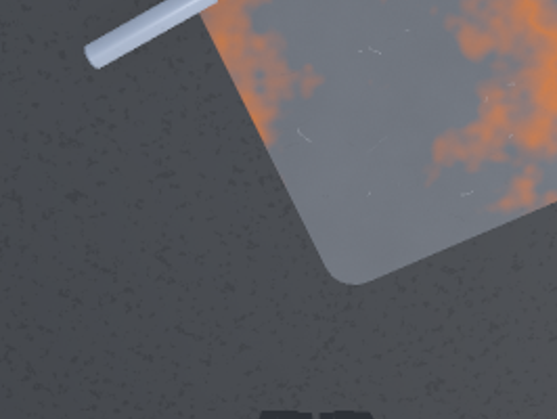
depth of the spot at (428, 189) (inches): 14
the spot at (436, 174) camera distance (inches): 14
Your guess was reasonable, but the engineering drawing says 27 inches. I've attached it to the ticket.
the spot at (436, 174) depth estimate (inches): 27
